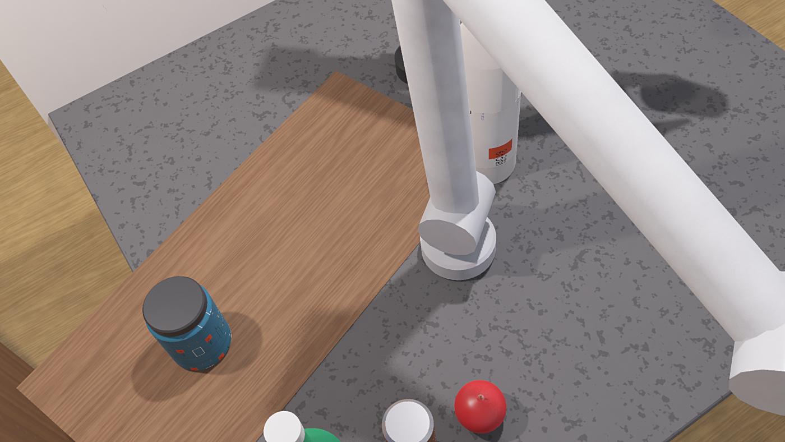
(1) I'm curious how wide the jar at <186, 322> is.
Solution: About 7.7 cm.
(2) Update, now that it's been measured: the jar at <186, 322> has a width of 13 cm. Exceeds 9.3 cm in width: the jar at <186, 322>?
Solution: Yes
